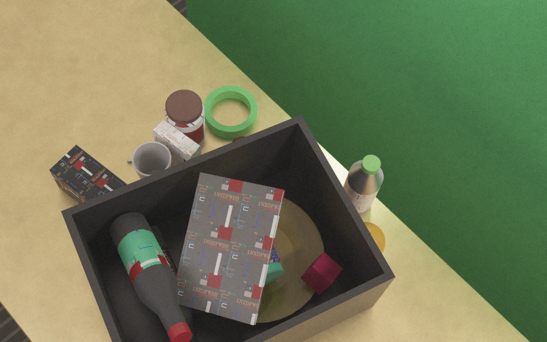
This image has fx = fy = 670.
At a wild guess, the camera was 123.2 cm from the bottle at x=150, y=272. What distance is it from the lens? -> 97.1 cm
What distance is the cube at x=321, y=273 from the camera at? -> 106.3 cm
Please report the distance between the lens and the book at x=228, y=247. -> 99.1 cm
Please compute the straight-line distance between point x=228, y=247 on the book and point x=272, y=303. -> 15.6 cm
